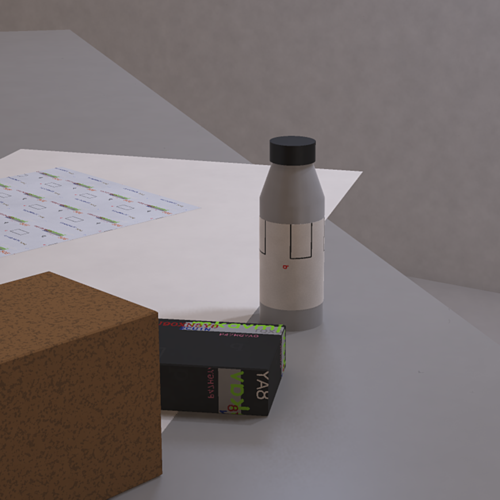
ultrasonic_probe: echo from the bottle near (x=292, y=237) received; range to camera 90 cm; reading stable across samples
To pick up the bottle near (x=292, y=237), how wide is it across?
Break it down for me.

Depth = 90.0 cm, as given
Edge pixels: (259, 233), (324, 233)
Size in the image = 324 - 259 = 65 px
Focal length: about 1240 px
Physical size = depth * size in the image / focal length = 90.0 * 65 / 1240 = 4.7 cm
